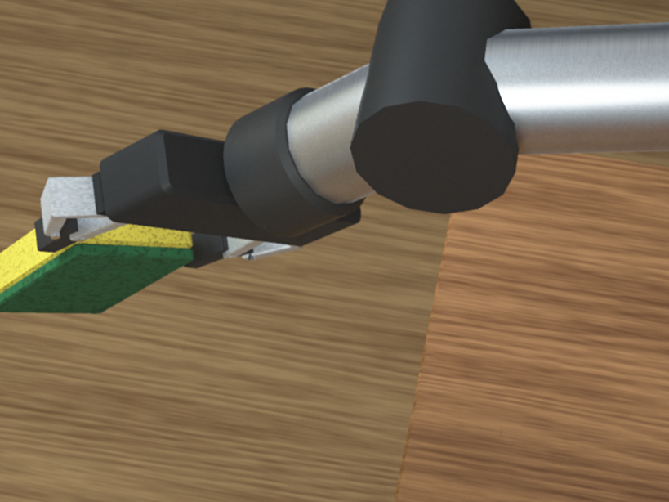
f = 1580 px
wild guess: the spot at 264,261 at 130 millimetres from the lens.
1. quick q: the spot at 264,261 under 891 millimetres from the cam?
No.
